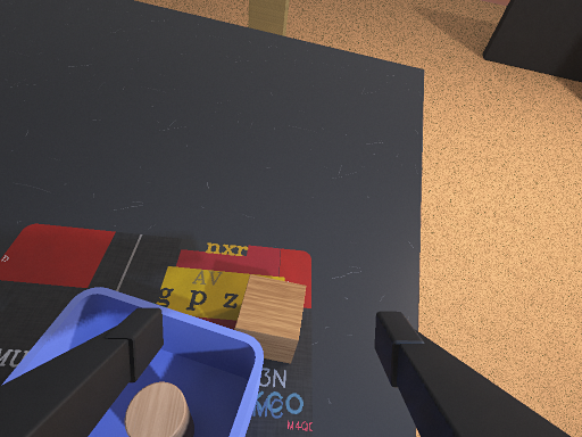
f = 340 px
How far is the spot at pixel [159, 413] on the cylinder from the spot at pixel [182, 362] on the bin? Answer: It comes to 2.8 inches.
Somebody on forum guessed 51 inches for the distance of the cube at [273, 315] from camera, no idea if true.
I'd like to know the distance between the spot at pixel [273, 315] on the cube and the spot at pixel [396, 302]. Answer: That's roughly 5 inches.
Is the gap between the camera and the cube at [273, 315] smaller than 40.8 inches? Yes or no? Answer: yes
